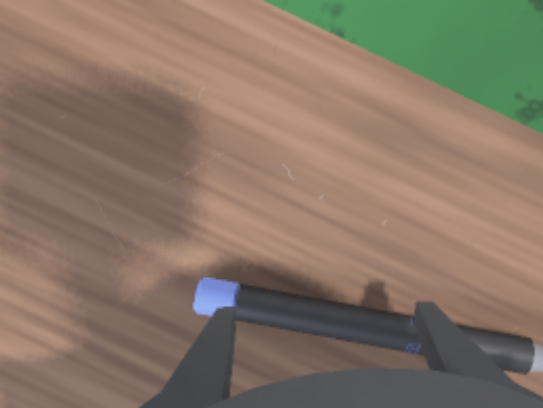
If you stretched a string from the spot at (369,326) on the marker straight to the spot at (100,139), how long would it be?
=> 10.4 cm
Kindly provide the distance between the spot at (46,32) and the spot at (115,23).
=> 2.2 cm
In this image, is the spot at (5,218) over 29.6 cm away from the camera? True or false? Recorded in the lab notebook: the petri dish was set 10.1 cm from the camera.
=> false
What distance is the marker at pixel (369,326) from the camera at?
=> 19.1 cm
